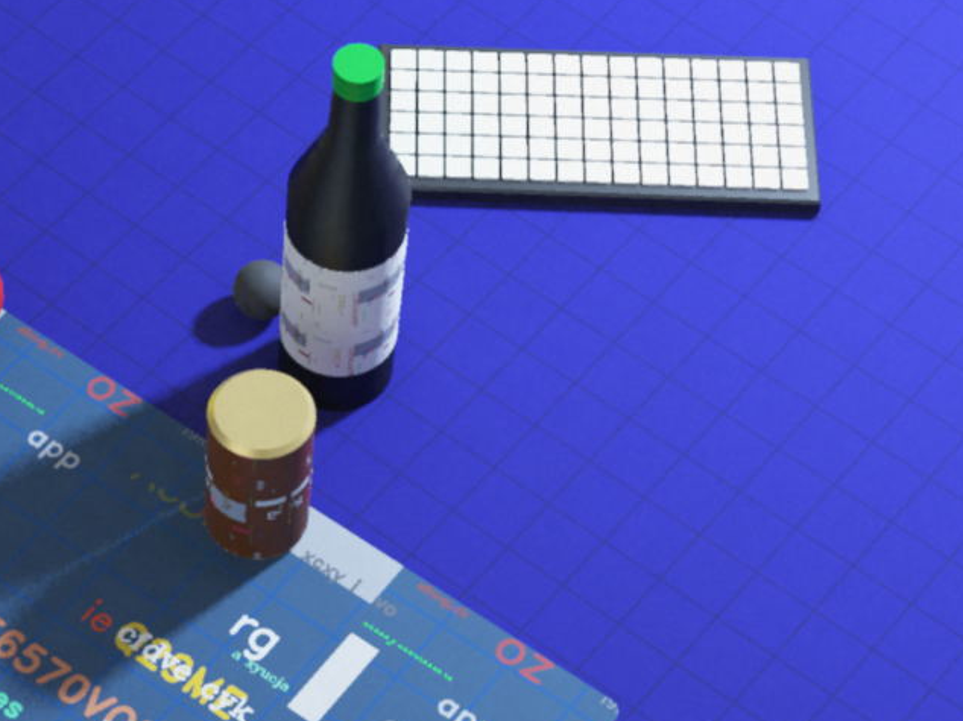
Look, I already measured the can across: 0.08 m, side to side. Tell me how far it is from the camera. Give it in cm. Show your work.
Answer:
True size ≈ 8.0 cm, as given
Edge pixels: (207, 463), (312, 465)
Size in the image = √((312 - 207)² + (465 - 463)²) = 105 px
Focal length ≈ 3250 px
Depth = focal length × true size / size in the image = 3250 × 8.0 / 105 = 247.6 cm
